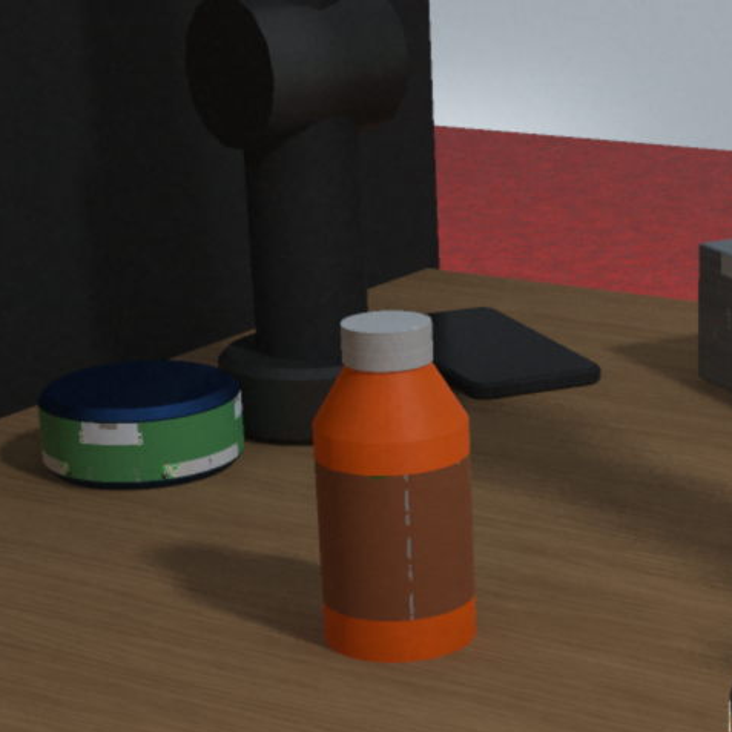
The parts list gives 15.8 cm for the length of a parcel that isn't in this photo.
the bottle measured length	11.7 cm
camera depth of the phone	110.5 cm
